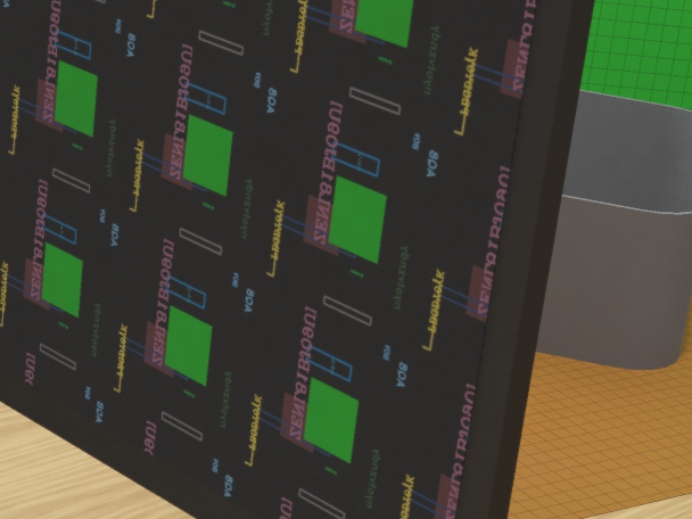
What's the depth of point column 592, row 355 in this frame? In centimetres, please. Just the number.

103.9

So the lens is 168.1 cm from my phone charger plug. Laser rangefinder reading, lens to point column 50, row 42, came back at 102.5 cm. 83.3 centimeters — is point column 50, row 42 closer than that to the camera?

no

